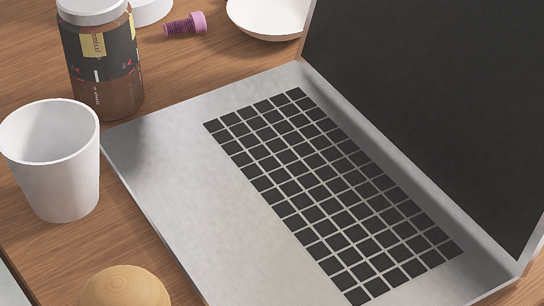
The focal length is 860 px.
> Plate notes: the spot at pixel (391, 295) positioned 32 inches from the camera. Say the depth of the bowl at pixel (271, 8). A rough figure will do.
Approximately 47 inches.
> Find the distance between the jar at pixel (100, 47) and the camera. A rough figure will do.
Approximately 37 inches.
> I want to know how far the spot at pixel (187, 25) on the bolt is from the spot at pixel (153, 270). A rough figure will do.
Approximately 16 inches.
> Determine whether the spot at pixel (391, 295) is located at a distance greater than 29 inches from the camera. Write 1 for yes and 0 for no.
1
